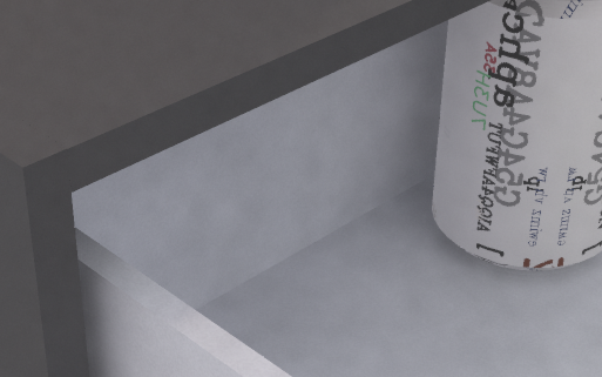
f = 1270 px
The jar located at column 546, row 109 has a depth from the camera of 46.9 cm.
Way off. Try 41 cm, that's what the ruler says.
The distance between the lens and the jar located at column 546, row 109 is 41 cm.
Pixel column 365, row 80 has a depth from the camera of 44.6 cm.
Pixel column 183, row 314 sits 27 cm from the camera.
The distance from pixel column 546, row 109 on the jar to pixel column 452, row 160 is 4.5 cm.
